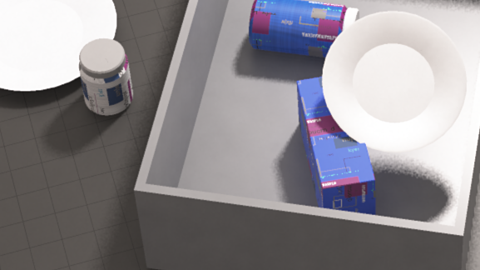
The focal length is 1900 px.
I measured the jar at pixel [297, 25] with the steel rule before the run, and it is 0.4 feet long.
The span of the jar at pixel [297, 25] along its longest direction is 0.4 feet.
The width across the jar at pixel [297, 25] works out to 0.2 feet.
